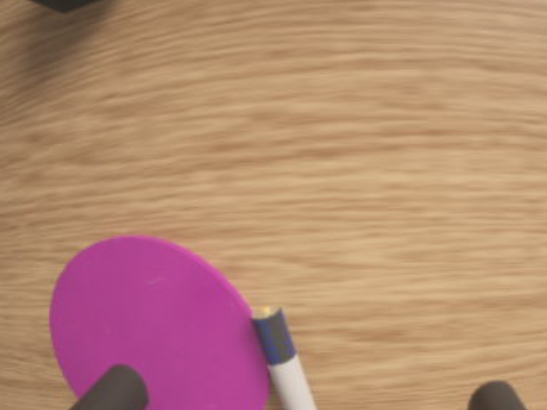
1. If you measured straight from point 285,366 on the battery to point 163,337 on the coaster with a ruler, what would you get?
45 mm
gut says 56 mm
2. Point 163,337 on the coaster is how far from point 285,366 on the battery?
They're about 45 mm apart.
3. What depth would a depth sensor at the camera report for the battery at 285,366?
Roughly 118 mm from the viewpoint.
